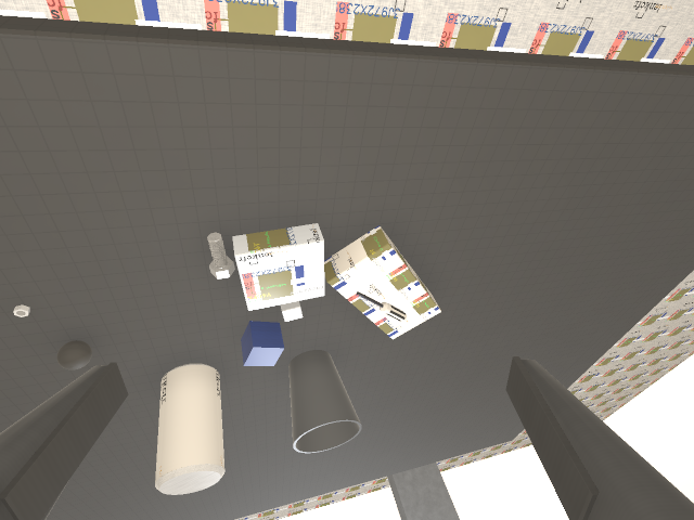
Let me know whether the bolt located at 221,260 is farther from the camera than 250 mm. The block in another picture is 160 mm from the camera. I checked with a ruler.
Yes
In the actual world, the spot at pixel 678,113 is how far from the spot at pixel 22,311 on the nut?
About 653 mm, straight-line.
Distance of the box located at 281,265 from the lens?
The camera is 345 mm from the box located at 281,265.
